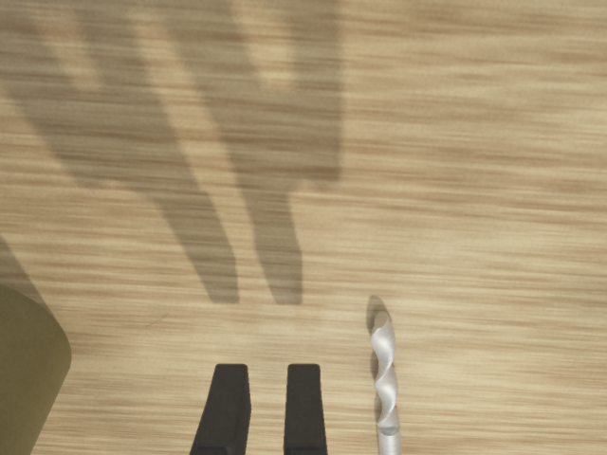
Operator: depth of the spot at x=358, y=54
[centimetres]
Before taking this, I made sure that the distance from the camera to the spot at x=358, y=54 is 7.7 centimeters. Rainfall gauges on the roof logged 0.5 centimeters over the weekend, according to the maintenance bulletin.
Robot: 7.7 centimeters
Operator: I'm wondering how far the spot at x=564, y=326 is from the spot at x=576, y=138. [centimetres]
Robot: 5 centimeters
